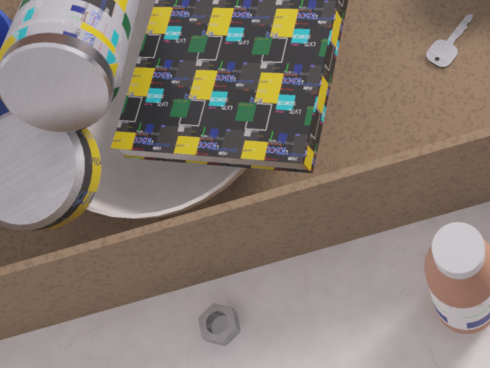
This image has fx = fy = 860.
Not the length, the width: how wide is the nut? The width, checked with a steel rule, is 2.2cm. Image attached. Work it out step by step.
True size = 2.2 cm (as stated)
So the width is 2.2 cm.
